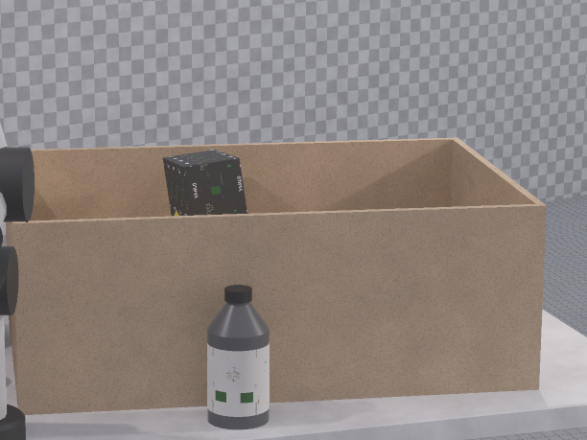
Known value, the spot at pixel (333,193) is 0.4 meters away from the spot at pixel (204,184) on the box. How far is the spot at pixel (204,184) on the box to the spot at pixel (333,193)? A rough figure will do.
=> 0.4 meters
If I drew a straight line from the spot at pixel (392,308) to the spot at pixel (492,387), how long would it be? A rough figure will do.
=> 0.2 meters
